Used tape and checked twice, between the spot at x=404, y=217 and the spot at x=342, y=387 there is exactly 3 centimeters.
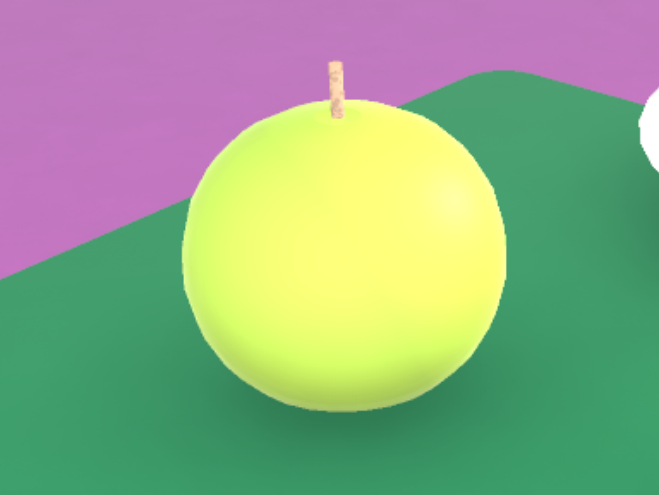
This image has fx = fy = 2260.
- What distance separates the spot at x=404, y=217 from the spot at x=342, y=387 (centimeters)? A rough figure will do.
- 3 centimeters
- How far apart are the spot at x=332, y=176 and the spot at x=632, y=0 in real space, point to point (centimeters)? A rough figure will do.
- 222 centimeters
